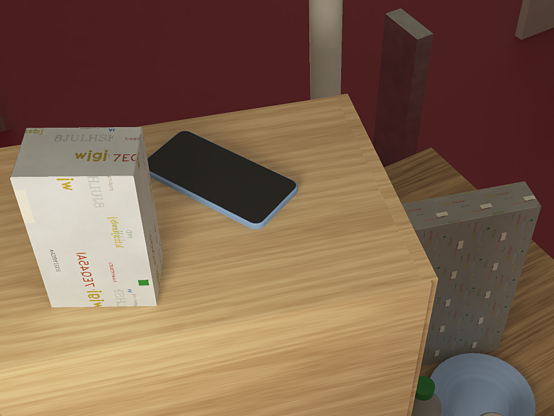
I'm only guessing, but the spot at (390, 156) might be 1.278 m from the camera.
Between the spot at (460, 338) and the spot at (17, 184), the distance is 0.827 m.
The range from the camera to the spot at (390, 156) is 2.892 m.
